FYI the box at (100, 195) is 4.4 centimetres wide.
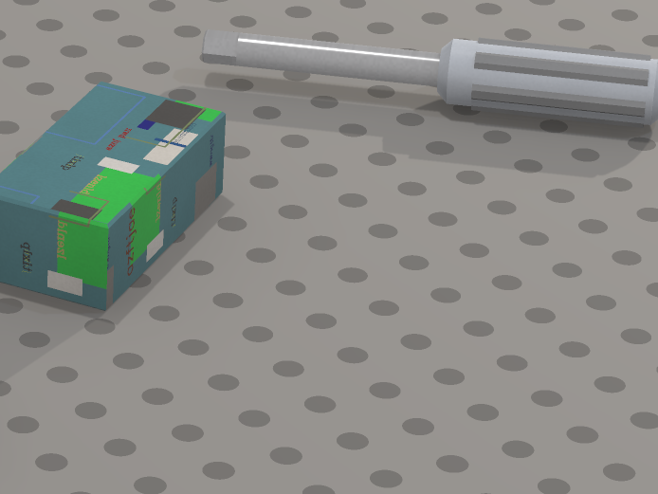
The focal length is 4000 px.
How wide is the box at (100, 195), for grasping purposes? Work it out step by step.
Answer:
True span ≈ 4.4 cm (your figure)
So the width is 4.4 cm.
